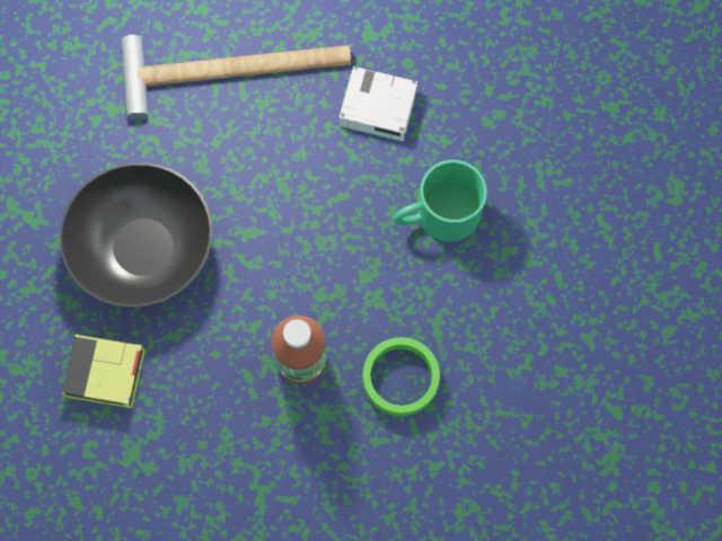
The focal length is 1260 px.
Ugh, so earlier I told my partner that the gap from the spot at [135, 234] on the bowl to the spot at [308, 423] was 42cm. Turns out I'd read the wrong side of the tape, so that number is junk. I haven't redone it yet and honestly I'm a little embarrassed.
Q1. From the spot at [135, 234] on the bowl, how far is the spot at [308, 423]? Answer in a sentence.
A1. Between the spot at [135, 234] on the bowl and the spot at [308, 423], the distance is 33cm.

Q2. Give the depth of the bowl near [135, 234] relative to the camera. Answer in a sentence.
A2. The depth at the bowl near [135, 234] is 161cm.

